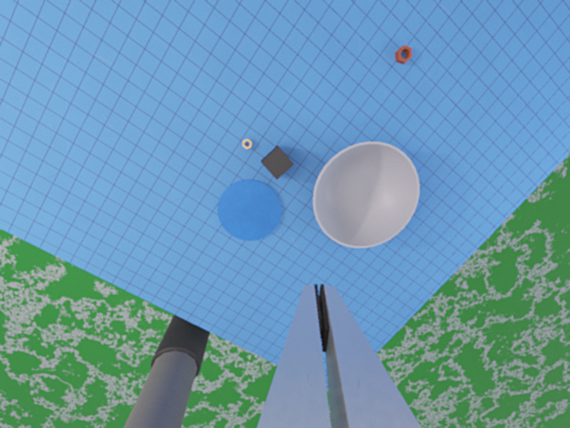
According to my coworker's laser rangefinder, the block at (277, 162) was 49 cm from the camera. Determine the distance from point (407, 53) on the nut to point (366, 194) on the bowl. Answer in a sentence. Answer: It comes to 28.1 cm.
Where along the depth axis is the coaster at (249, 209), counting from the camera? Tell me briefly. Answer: 55.5 cm.
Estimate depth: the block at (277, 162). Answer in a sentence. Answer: It's 49 cm.
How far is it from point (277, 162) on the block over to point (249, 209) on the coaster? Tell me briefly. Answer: Straight line: 12.7 cm.
